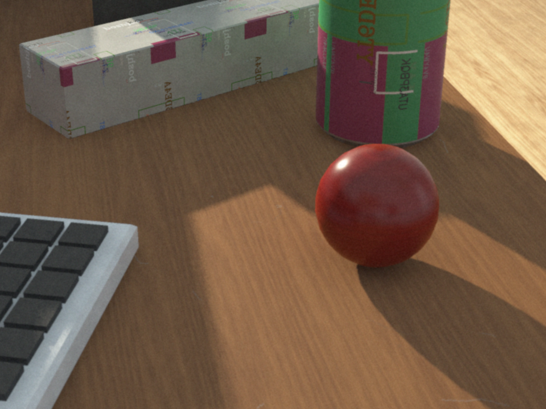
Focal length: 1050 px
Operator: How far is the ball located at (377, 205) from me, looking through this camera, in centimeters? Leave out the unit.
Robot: 40.7
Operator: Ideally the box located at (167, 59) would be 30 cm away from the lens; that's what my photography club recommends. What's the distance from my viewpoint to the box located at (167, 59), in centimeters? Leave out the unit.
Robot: 56.6
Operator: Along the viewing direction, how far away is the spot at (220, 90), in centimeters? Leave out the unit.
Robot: 59.9
